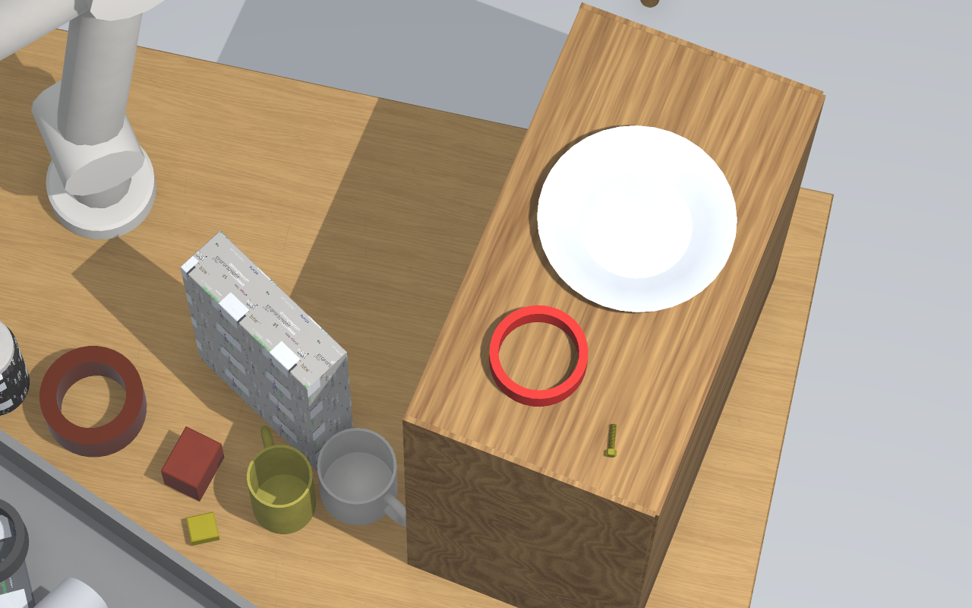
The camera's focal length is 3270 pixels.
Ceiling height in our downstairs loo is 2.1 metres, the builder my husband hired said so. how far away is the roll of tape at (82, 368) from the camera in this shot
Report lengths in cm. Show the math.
Real size: about 11.3 cm
Edges: (44, 418), (142, 385)
Size in pixels = sqrt((142 - 44)^2 + (418 - 385)^2) = 103 px
Depth = focal length * real size / size in pixels = 3270 * 11.3 / 103 = 358.7 cm
